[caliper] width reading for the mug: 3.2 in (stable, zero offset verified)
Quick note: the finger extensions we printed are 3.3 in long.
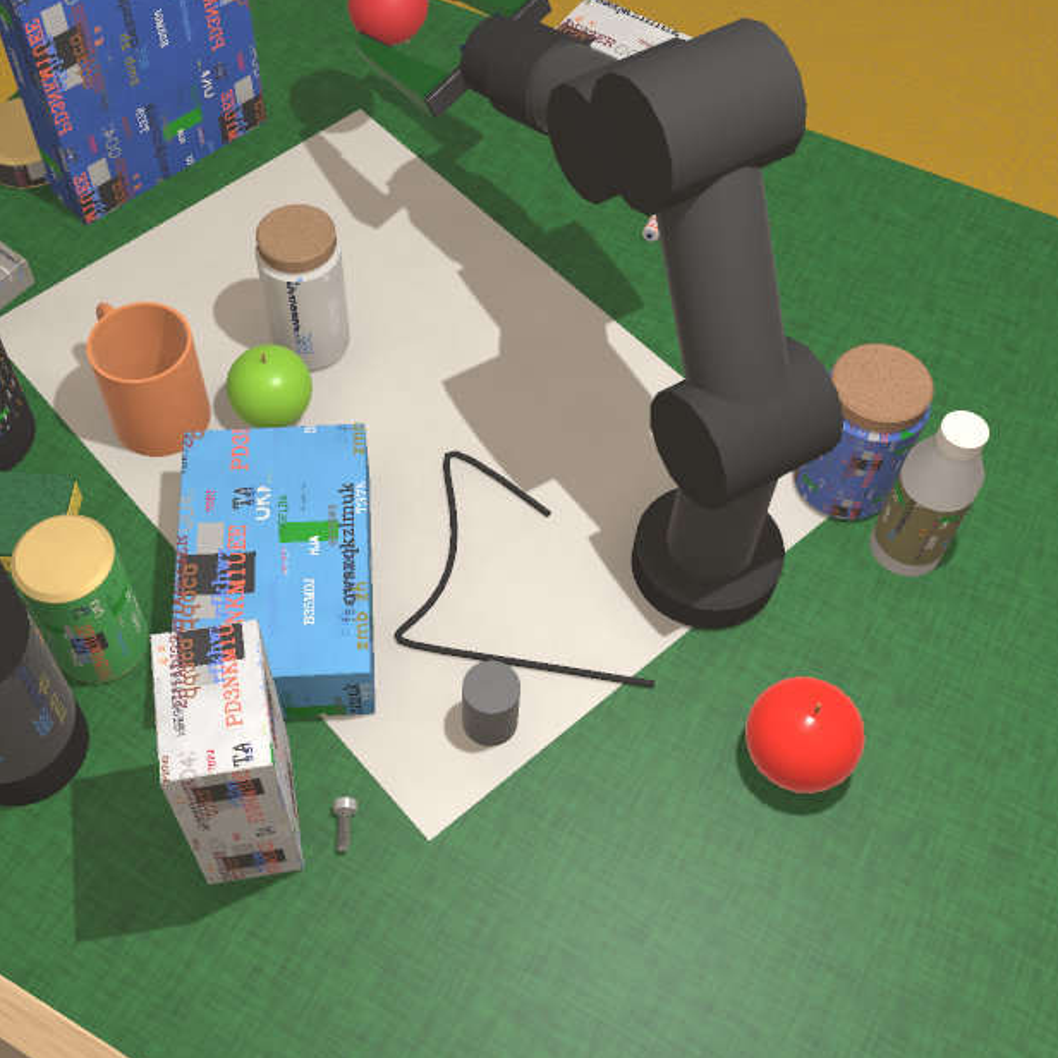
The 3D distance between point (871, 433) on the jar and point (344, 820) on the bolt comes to 19.2 in.
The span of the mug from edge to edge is 3.2 in.
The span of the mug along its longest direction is 5.1 in.
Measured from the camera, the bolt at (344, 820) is 39.9 in away.
